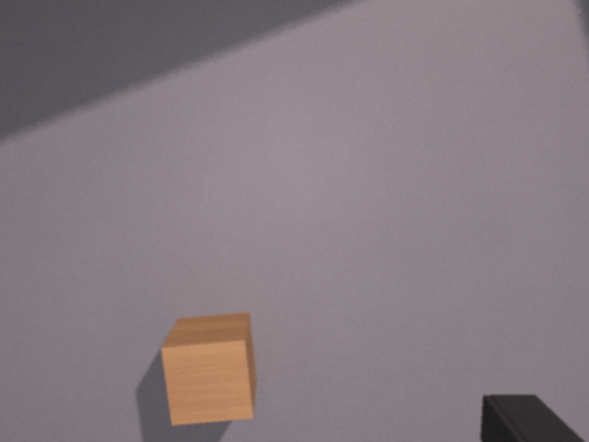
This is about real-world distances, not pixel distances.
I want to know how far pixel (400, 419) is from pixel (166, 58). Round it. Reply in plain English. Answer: Straight line: 12cm.
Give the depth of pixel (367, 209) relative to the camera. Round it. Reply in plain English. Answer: Pixel (367, 209) sits about 14cm away.
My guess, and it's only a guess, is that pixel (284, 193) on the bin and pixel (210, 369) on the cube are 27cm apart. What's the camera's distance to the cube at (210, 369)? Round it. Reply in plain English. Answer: The cube at (210, 369) sits about 13cm away.
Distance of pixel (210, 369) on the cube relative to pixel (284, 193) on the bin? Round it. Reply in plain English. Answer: ~5cm
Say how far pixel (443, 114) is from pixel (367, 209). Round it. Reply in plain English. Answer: Approximately 3cm.
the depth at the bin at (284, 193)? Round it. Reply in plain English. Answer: Around 14cm.
